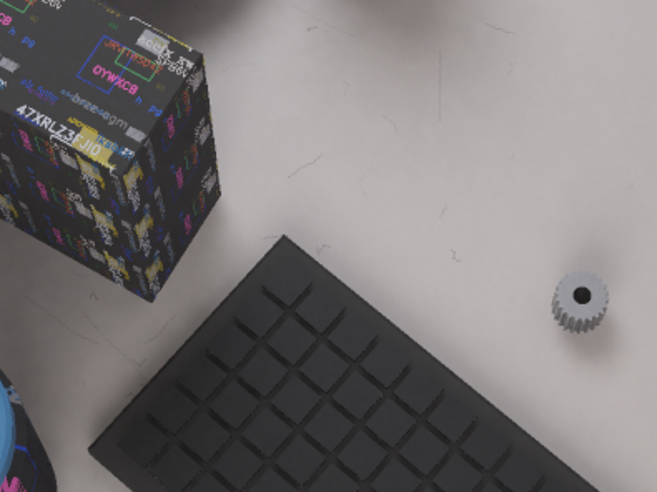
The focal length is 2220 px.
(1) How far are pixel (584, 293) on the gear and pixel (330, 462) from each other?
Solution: Approx. 0.138 m
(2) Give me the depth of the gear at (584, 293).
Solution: Approx. 0.997 m
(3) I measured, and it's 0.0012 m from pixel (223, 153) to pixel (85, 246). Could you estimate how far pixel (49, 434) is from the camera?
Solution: Approx. 0.988 m
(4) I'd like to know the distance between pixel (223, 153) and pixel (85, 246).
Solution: I think there's been a mix-up: it looks like 0.089 m, not 0.0012 m.
